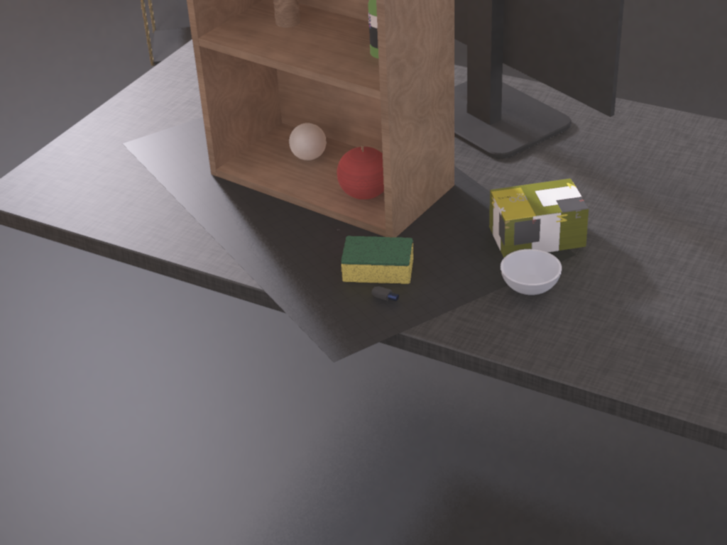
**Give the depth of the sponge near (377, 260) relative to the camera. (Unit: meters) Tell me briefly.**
1.67 m or so.

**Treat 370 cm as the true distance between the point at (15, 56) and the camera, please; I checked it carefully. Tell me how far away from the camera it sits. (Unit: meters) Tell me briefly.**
From what you told me, 3.7 m.

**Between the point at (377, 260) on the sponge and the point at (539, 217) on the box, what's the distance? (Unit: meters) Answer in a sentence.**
It comes to 0.23 m.

